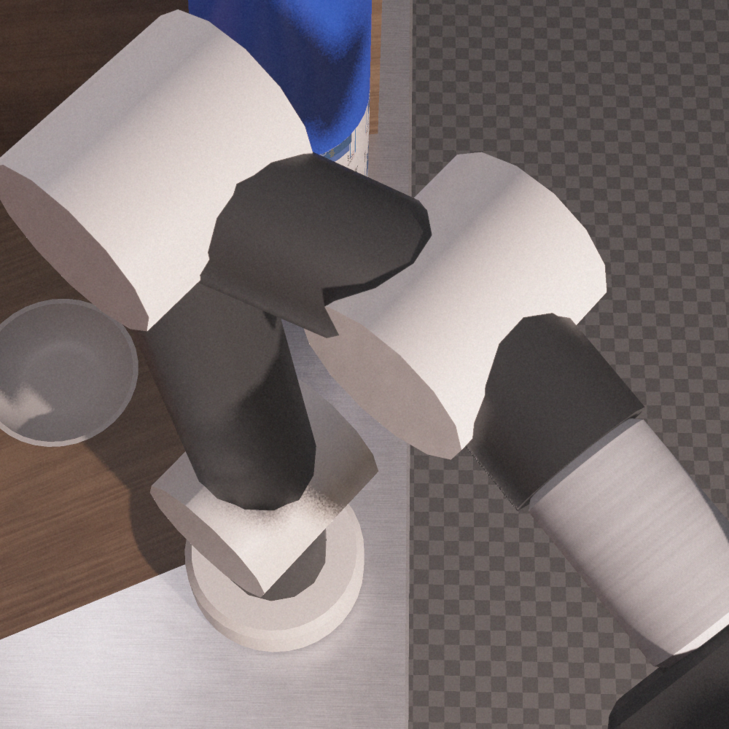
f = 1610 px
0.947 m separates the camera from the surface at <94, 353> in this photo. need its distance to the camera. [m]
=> 0.947 m
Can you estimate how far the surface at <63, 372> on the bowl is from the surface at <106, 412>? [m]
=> 0.039 m
